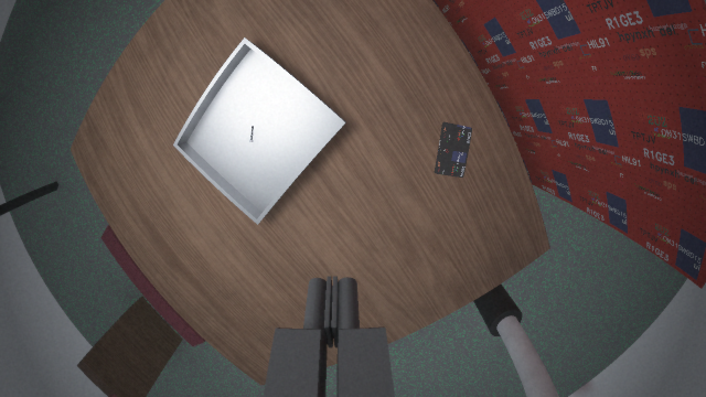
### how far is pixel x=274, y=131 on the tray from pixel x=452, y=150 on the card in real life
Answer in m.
That's roughly 0.29 m.

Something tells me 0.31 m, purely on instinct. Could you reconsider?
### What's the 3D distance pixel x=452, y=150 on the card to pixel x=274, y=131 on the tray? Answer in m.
Close to 0.29 m.

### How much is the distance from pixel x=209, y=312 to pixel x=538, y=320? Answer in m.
approx 2.1 m

